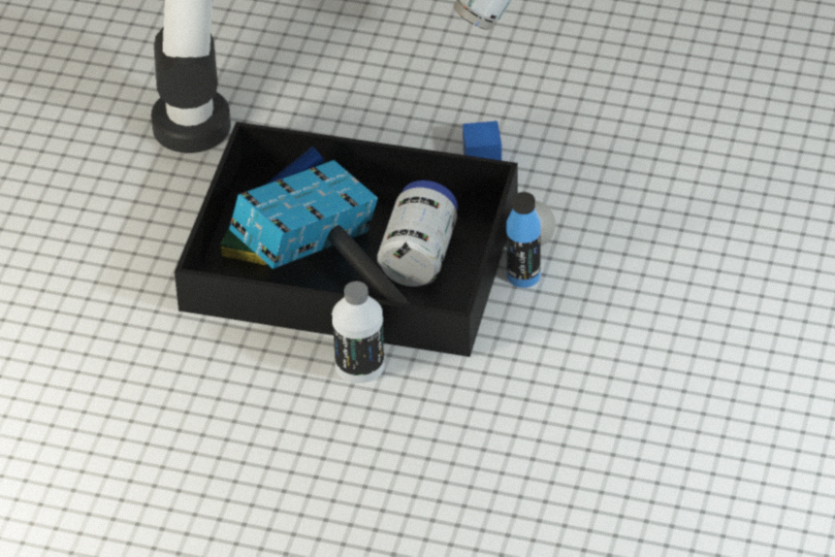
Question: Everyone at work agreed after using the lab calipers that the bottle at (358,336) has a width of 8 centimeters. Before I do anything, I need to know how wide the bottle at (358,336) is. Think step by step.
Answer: True span: about 8.0 cm (your figure)
There's nothing to calculate: the width is 8.0 cm.
